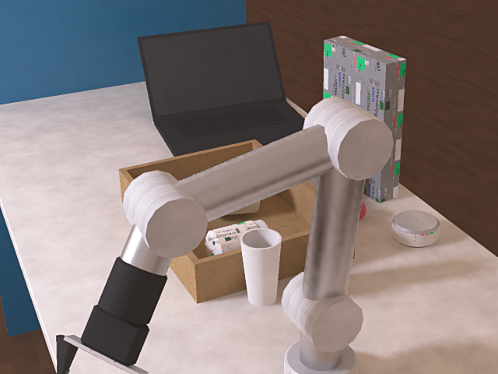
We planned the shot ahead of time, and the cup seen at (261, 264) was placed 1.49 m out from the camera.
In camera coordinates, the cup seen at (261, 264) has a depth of 1.49 m.
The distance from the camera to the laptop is 2.37 m.
